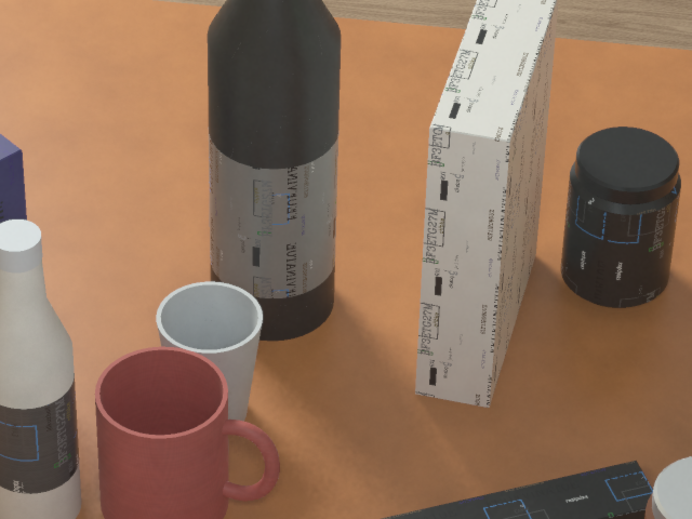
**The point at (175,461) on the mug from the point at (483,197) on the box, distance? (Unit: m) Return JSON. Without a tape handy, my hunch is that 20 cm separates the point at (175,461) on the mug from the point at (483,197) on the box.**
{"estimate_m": 0.26}

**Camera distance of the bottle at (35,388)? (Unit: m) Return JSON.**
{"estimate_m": 1.71}

